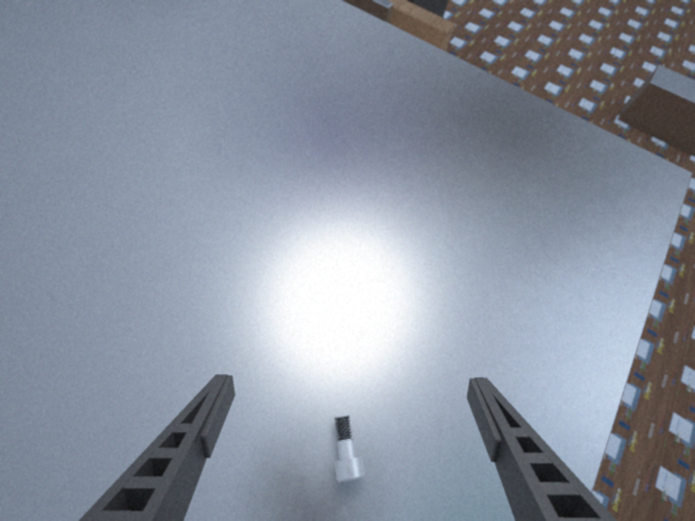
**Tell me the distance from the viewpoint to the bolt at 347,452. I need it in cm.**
Roughly 32.9 cm.

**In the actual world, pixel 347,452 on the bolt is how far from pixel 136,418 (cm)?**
Close to 19.5 cm.

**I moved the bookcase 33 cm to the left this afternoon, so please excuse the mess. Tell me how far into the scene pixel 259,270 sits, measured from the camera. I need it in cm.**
42.4 cm, roughly.

